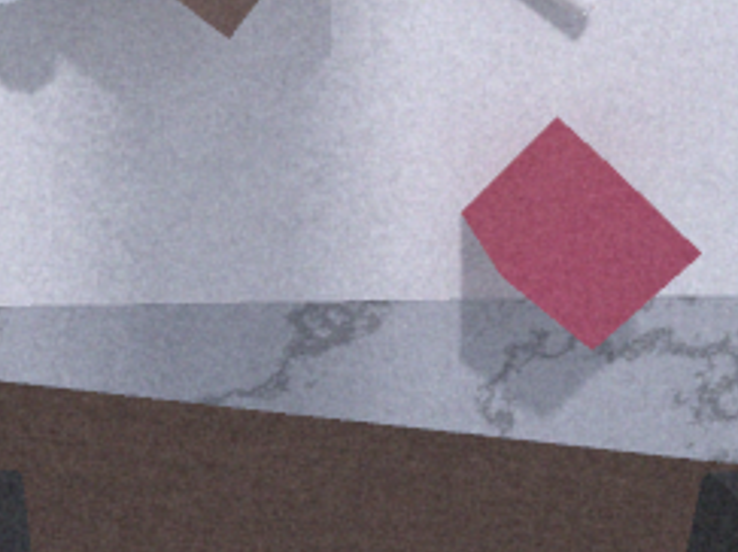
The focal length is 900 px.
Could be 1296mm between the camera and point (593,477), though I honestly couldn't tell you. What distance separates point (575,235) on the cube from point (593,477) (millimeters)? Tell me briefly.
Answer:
Close to 1282mm.
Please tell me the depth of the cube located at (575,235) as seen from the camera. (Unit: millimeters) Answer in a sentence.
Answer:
The camera is 279mm from the cube located at (575,235).
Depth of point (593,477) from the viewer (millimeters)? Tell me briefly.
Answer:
Approximately 1480mm.
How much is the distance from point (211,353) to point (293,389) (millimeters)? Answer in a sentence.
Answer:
They're about 36mm apart.
